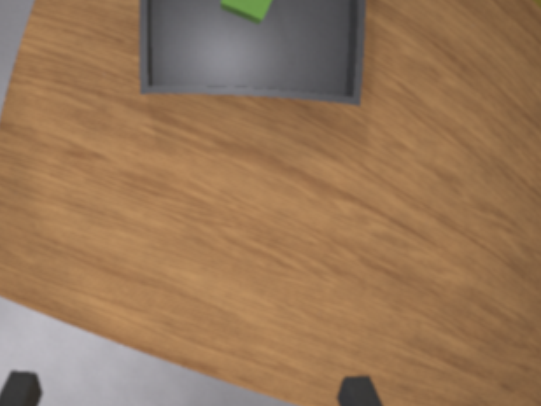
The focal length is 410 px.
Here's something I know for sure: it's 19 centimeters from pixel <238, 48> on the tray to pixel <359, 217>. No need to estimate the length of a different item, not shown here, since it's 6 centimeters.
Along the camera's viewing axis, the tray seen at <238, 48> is 34 centimeters out.
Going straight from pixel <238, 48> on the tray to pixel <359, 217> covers 19 centimeters.
